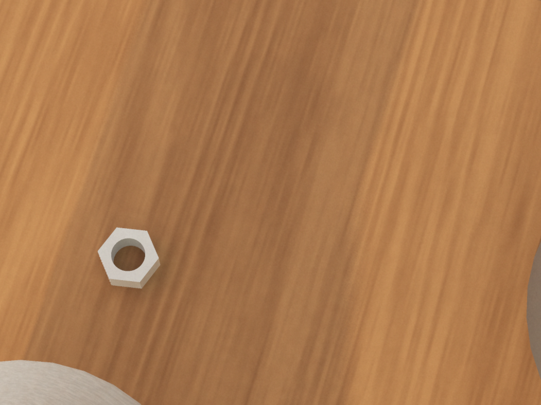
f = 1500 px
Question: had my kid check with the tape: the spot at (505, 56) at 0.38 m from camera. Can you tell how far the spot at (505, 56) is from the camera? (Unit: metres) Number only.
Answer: 0.38

